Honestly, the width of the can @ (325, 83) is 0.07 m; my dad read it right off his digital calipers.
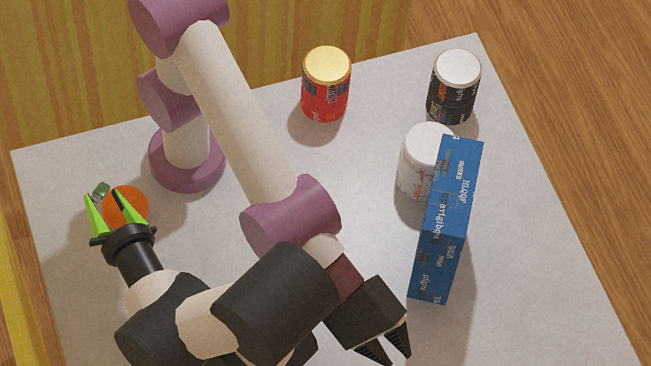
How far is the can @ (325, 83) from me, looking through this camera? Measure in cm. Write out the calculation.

Physical span = 7.0 cm (as stated)
Endpoints: (301, 81), (348, 86)
Span in the image = sqrt((348 - 301)^2 + (86 - 81)^2) = 47 px
Focal length ≈ 1340 px
Distance = focal length * physical span / span in the image = 1340 * 7.0 / 47 = 199.6 cm
